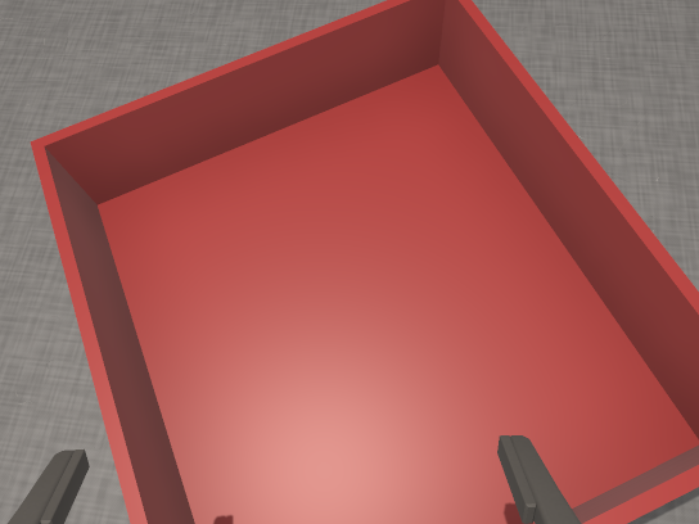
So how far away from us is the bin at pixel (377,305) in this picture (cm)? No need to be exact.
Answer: 28 centimeters.
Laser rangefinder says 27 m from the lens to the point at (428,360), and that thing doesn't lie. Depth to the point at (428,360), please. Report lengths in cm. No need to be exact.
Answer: It looks closer to 27 centimeters, so I'd double-check that 27 m.
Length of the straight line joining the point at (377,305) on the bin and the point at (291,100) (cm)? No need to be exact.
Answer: That's roughly 12 centimeters.
